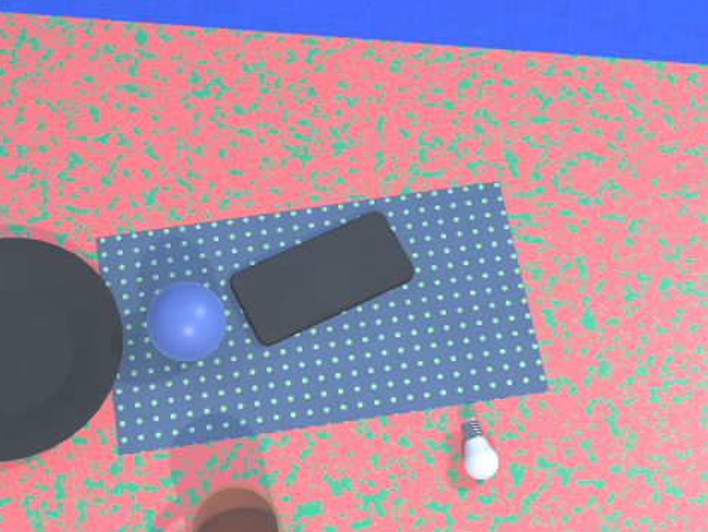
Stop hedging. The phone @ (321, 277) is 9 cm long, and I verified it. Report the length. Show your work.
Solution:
Physical size: about 9.0 cm (given)
There's nothing to calculate: the length is 9.0 cm.
